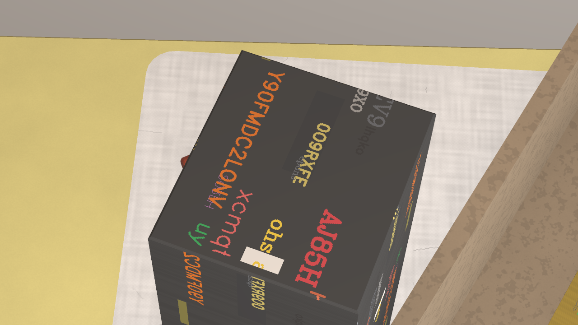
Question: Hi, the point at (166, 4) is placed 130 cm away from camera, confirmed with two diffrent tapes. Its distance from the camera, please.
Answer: 130 cm

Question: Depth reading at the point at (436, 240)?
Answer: 79.5 cm

